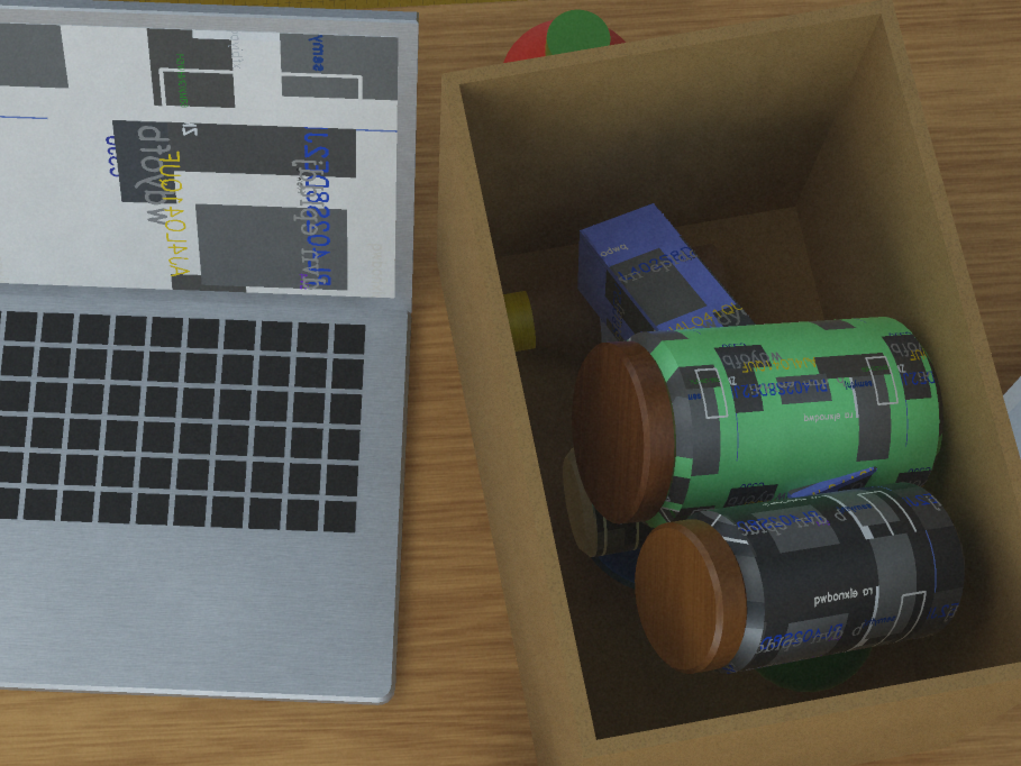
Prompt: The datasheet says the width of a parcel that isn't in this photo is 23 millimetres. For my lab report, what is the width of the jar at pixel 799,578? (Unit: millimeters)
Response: Probably around 65 millimetres.

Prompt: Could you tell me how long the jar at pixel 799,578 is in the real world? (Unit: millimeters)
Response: Somewhere around 138 millimetres.

